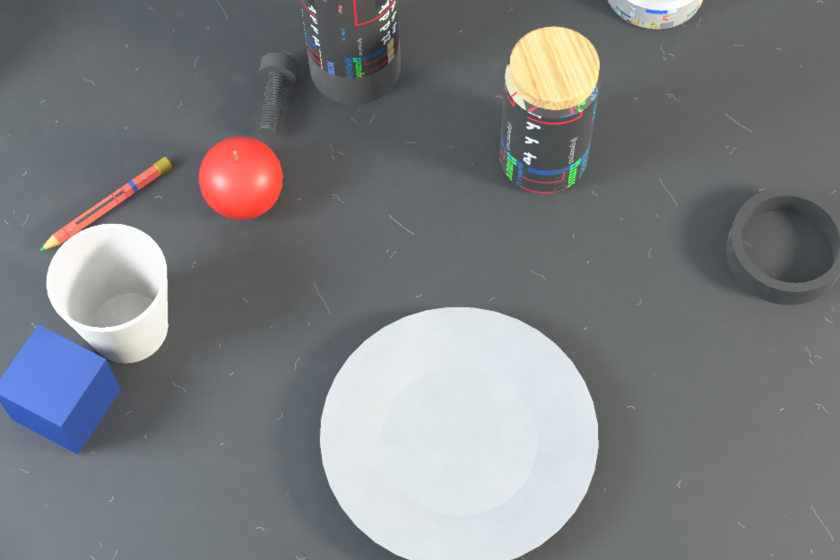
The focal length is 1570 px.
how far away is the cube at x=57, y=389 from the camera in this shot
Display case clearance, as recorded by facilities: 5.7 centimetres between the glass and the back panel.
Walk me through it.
Actual span ≈ 7.9 cm
Opposite edges: (13, 359), (102, 418)
Span in the image = √((102 - 13)² + (418 - 359)²) = 107 px
Depth = focal length × actual span / span in the image = 1570 × 7.9 / 107 = 115.9 cm
